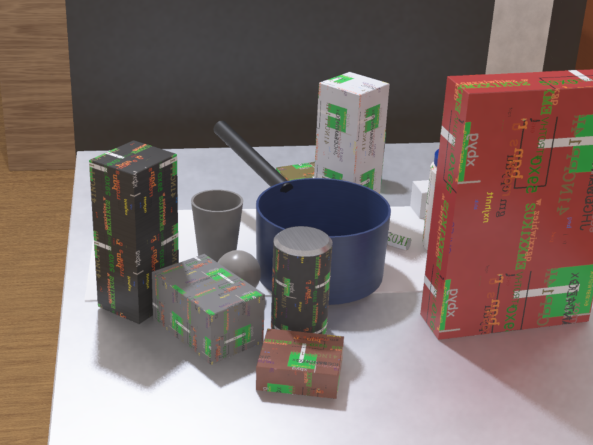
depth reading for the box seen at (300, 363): 1028 millimetres.
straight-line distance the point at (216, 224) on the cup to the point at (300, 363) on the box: 253 millimetres.
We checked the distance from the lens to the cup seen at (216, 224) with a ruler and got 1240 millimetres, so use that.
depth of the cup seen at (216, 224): 1240 millimetres.
